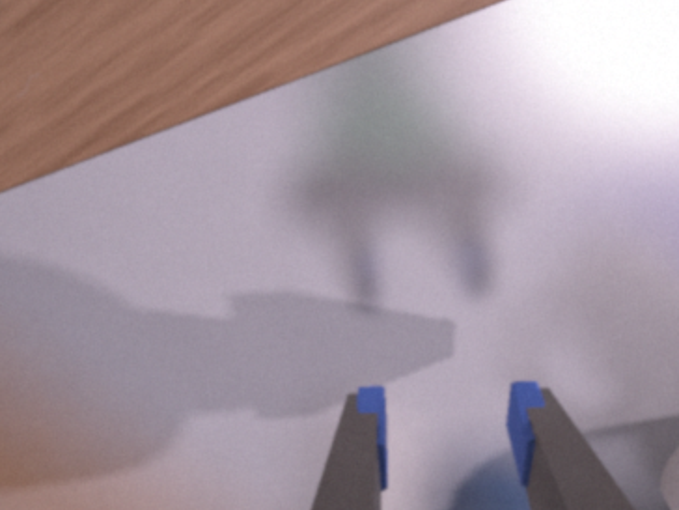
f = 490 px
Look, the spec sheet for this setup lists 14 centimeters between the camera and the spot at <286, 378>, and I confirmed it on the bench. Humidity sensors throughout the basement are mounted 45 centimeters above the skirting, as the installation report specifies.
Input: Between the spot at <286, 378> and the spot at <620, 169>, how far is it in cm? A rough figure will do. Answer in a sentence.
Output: I get 10 centimeters.
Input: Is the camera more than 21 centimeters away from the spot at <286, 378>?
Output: no
